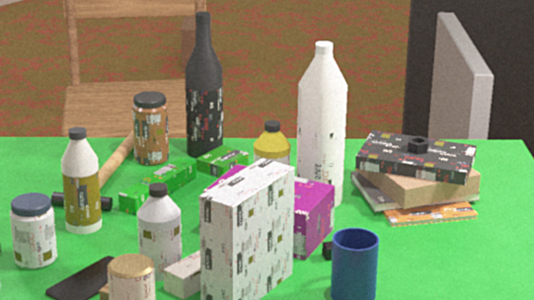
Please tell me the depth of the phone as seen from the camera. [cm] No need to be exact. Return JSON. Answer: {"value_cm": 159}
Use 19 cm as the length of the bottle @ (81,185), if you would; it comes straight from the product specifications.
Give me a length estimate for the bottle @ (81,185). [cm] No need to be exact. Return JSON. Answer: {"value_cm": 19}
